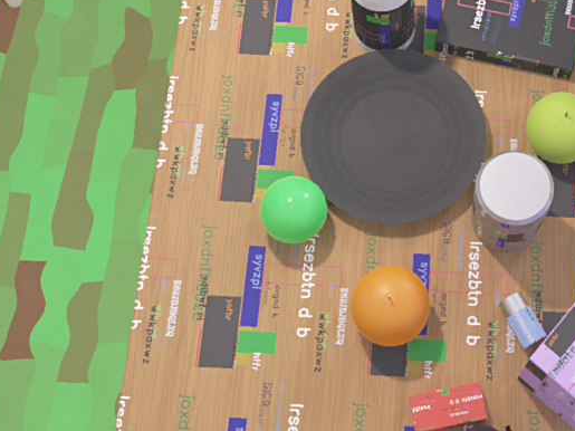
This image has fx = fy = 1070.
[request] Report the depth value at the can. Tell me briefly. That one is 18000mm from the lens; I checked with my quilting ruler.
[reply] Roughly 998mm. The 18000mm figure must have the wrong number or unit.
